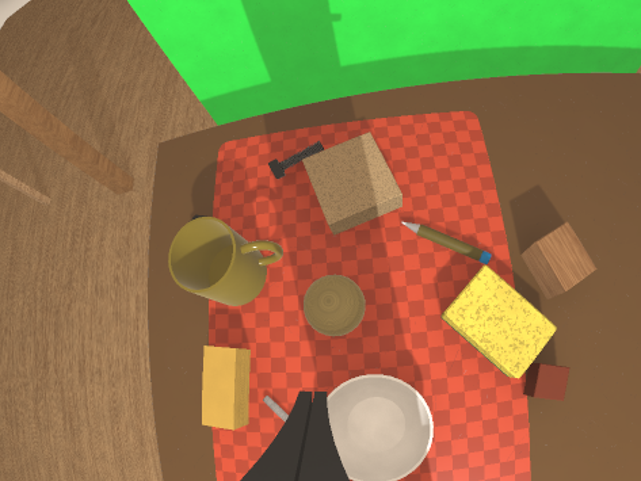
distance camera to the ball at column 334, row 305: 0.365 m
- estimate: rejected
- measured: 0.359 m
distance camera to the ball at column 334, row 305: 0.359 m
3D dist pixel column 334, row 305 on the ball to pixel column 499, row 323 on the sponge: 0.17 m
